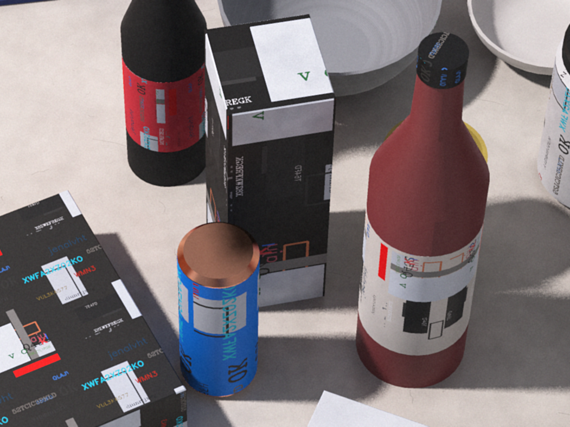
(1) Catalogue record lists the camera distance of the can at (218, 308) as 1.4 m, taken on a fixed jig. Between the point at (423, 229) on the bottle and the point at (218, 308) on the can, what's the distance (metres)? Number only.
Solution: 0.14
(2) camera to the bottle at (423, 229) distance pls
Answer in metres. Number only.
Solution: 1.35
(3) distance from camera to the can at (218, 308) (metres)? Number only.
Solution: 1.4
